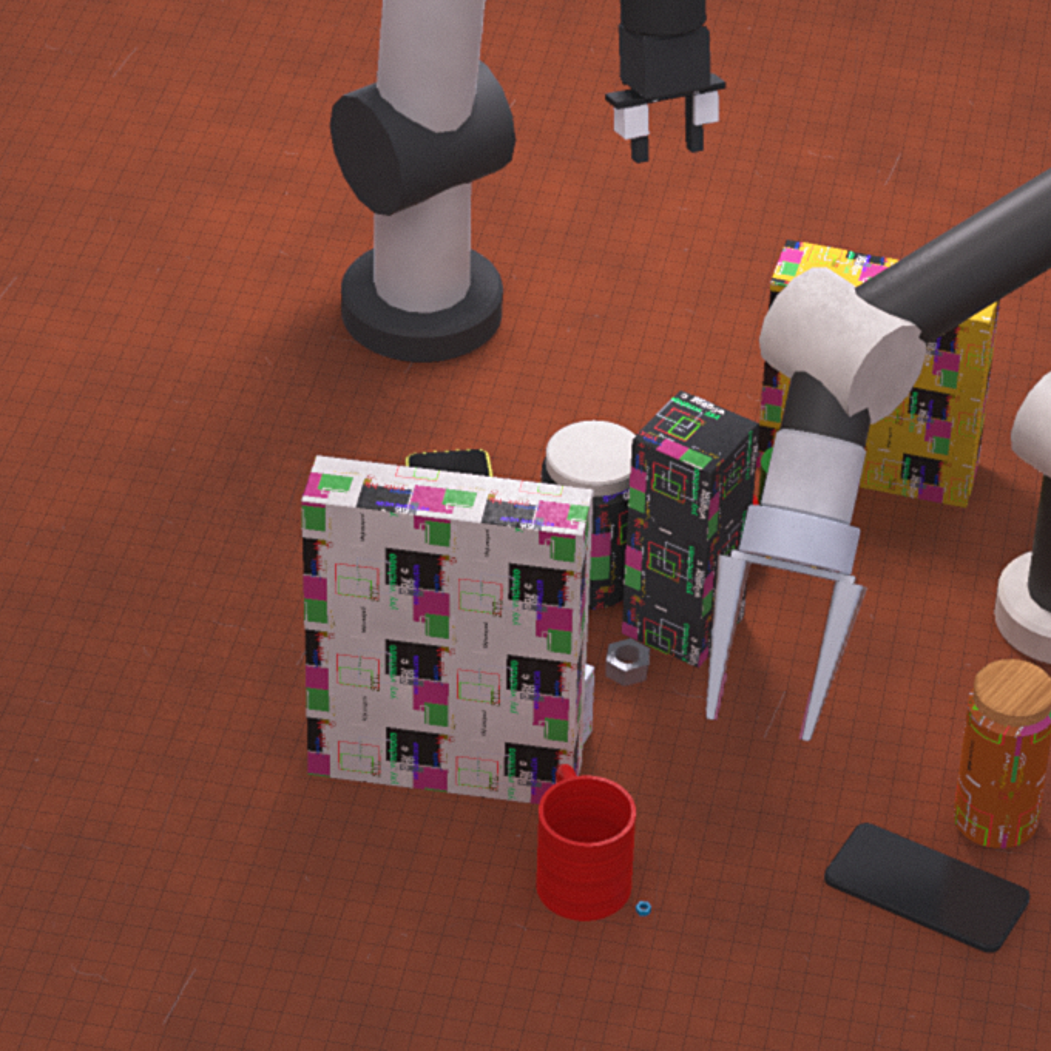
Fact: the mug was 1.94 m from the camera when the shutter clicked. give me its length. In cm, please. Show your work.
Depth = 194.0 cm (your figure)
Opposite edges: (582, 920), (589, 777)
Span in pixels = sqrt((589 - 582)^2 + (920 - 777)^2) = 143 px
Focal length ≈ 3610 px
Actual span = depth * span in pixels / focal length = 194.0 * 143 / 3610 = 7.7 cm
